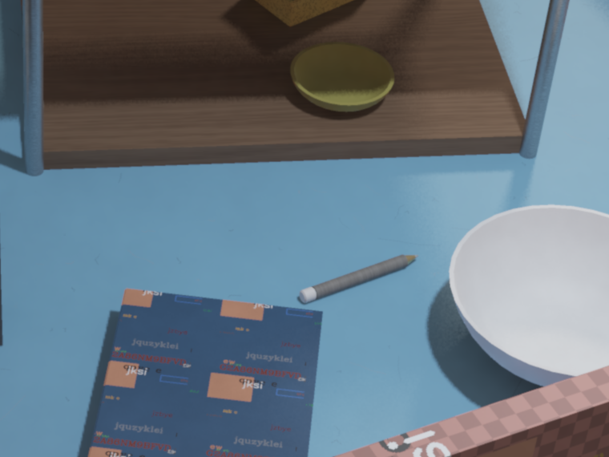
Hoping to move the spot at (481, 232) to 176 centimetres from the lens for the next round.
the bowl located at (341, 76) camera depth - 152 centimetres.
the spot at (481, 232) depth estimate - 135 centimetres.
